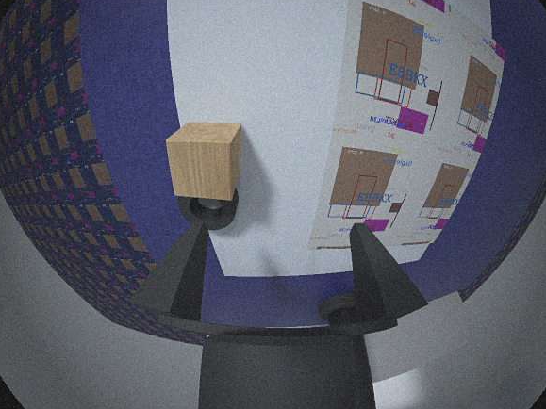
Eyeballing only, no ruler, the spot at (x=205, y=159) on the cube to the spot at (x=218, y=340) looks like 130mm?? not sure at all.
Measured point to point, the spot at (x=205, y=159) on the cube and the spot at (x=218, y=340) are 102mm apart.
